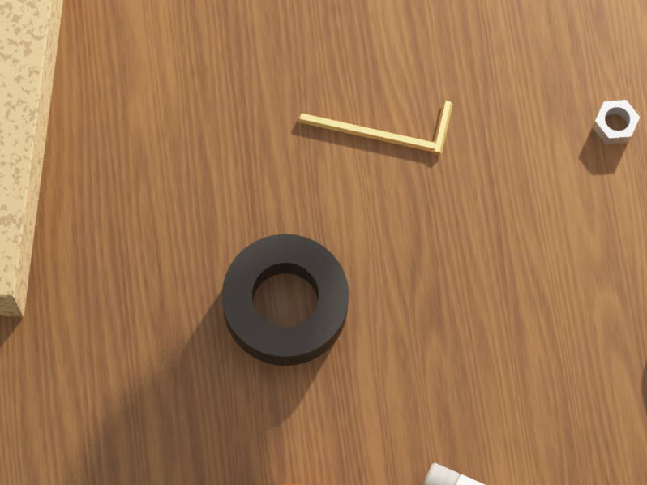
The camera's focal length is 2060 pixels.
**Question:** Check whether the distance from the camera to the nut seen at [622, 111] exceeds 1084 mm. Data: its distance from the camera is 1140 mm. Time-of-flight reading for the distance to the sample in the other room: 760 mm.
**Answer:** yep

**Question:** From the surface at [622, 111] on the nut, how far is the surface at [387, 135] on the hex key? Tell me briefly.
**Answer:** 131 mm

